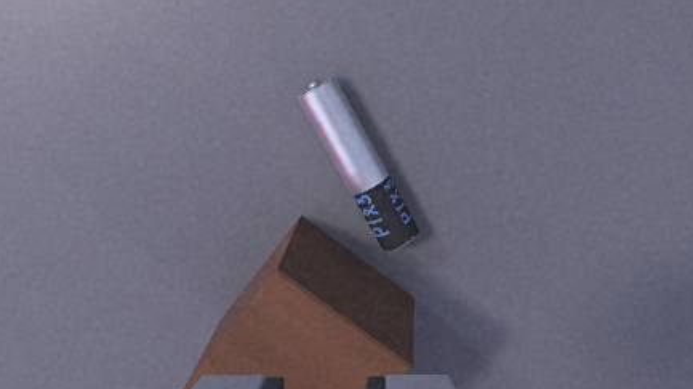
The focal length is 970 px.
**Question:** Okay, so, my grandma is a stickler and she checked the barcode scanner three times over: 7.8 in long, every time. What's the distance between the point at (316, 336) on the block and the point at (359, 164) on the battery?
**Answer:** Somewhere around 1.8 in.

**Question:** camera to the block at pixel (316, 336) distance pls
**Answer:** Roughly 8.2 in.

